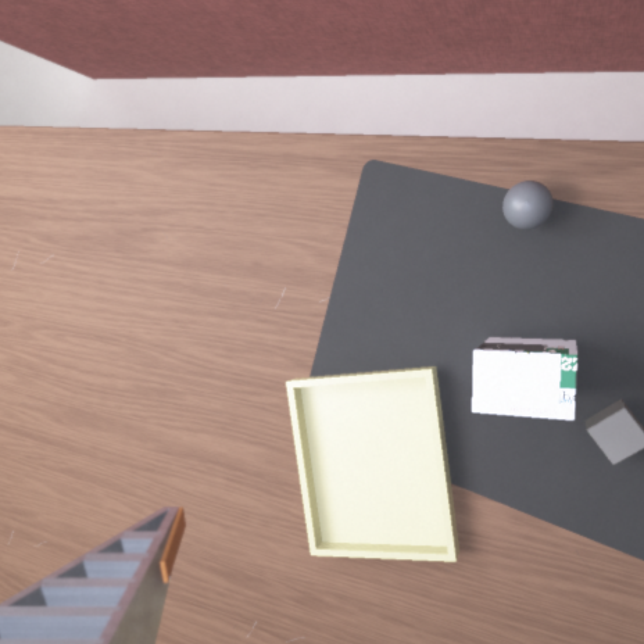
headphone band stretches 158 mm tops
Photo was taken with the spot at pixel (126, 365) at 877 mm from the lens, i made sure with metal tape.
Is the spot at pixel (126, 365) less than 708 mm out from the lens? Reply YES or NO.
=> NO.
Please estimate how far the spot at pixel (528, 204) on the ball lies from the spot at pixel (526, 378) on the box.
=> Around 184 mm.
